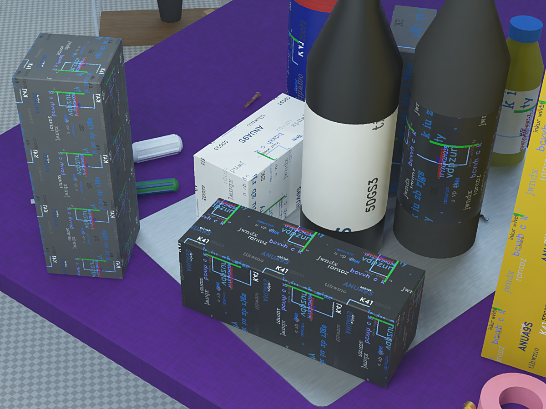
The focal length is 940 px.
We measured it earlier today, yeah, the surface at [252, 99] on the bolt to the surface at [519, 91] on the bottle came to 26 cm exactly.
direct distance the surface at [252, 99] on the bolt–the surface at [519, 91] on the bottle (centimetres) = 26
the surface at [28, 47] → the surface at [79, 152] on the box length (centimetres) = 168.4
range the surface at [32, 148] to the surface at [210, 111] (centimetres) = 28.4
